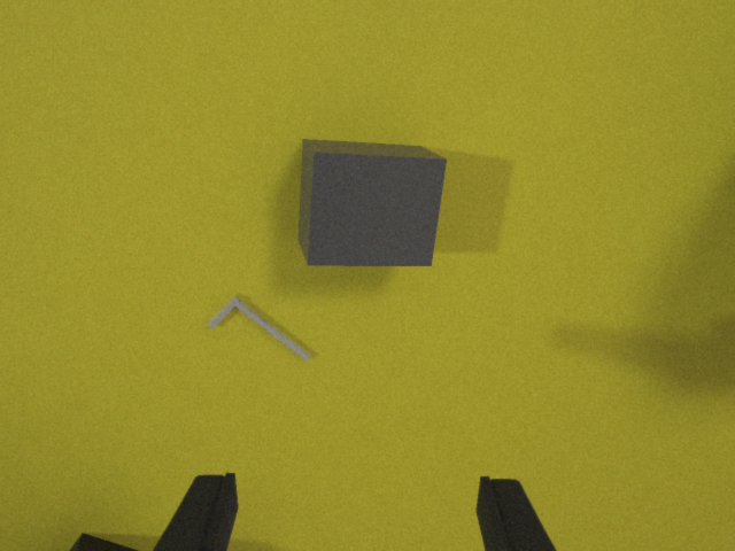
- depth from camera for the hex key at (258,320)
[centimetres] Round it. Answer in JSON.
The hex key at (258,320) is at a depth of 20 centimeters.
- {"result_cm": 20}
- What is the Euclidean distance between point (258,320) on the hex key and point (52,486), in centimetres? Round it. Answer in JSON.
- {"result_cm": 10}
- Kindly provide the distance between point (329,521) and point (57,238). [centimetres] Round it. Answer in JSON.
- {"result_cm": 17}
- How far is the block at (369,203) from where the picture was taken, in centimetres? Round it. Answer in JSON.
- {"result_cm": 17}
